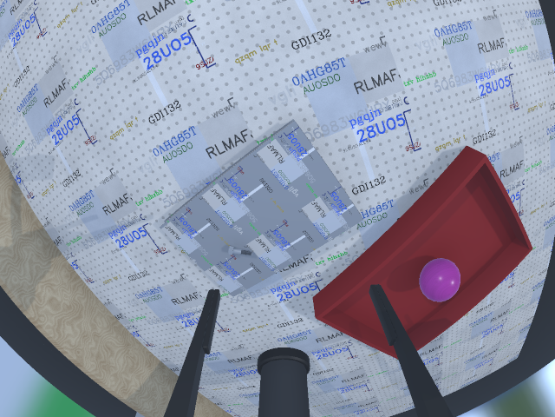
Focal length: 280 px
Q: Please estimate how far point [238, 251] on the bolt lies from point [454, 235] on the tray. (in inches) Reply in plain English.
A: Roughly 11 in.
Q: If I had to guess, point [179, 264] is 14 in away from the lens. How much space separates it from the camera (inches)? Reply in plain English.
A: The camera is 13 in from point [179, 264].
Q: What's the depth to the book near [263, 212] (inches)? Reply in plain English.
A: Its depth is about 11 in.
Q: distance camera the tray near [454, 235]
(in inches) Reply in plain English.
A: 12 in.
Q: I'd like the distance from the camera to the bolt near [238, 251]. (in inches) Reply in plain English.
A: That's 12 in.
